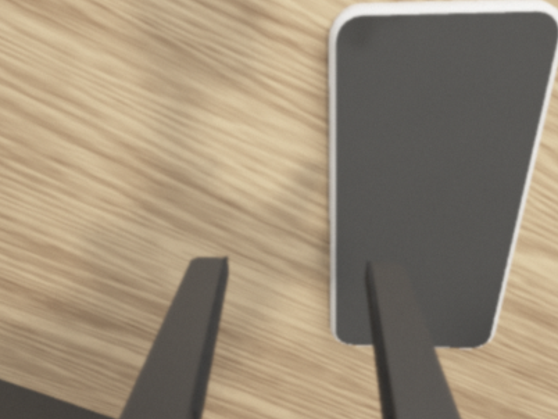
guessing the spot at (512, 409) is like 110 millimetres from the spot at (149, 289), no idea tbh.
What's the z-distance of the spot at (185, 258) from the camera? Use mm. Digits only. 228
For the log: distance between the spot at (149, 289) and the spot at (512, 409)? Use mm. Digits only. 191
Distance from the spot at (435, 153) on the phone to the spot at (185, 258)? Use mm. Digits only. 114
